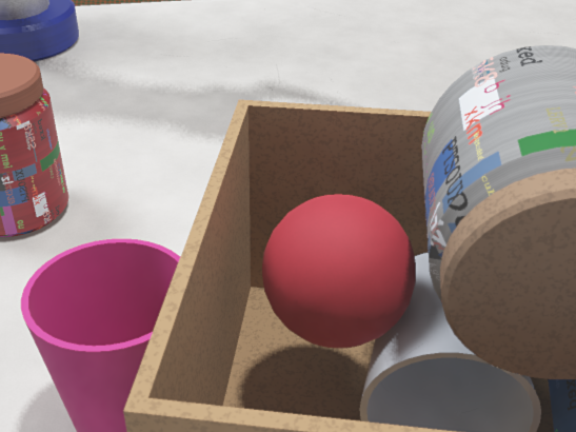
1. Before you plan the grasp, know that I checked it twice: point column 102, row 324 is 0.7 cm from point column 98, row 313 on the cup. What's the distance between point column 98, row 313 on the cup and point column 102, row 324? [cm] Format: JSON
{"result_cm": 0.7}
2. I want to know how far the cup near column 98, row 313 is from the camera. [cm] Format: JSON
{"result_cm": 37.2}
